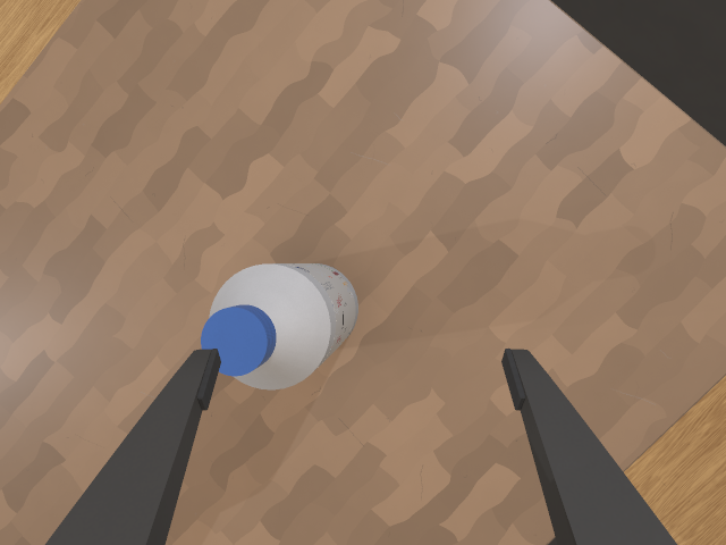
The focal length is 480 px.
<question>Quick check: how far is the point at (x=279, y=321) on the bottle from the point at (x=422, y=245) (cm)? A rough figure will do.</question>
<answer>About 15 centimeters.</answer>
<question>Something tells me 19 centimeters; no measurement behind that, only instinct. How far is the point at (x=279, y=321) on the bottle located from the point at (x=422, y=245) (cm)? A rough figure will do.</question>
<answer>About 15 centimeters.</answer>
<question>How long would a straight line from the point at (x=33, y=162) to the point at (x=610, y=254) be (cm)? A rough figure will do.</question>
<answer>About 45 centimeters.</answer>
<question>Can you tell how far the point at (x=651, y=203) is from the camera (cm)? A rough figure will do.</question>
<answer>About 33 centimeters.</answer>
